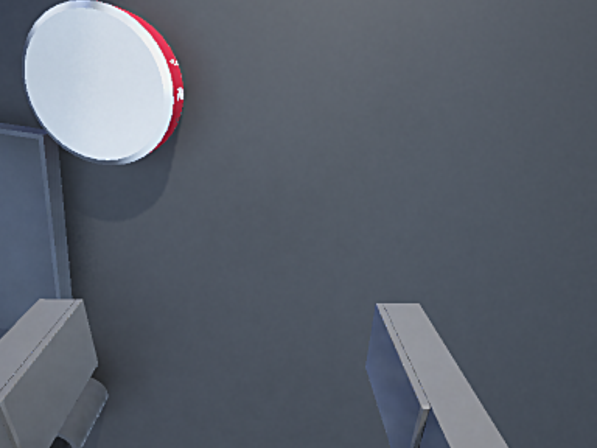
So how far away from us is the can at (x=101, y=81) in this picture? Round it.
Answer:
21 centimetres
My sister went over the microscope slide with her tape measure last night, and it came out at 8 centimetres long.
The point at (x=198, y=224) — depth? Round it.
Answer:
28 centimetres
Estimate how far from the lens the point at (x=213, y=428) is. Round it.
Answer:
36 centimetres
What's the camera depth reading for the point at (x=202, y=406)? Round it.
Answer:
35 centimetres
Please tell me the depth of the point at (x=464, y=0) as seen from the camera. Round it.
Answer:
25 centimetres
